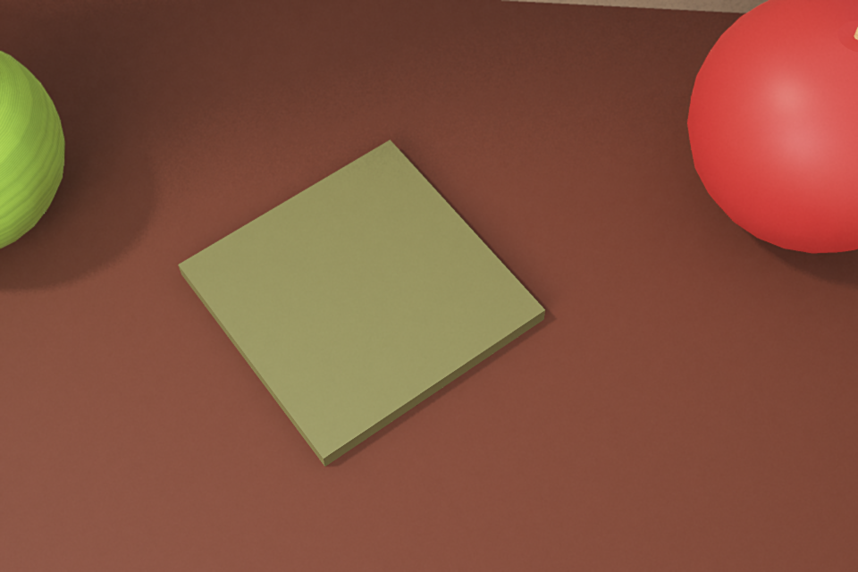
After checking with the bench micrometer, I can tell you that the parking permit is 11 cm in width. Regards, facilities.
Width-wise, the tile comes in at 8 cm.
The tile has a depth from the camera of 36 cm.
